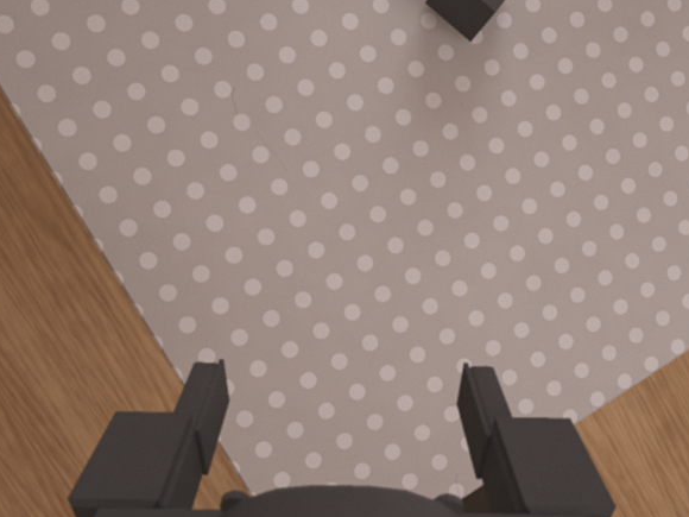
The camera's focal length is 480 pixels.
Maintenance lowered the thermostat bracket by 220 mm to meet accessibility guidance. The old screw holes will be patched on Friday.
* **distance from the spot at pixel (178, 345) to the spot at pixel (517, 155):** 205 mm
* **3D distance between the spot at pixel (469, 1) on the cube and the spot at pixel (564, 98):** 77 mm
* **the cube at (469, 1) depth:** 234 mm
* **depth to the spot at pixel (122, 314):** 824 mm
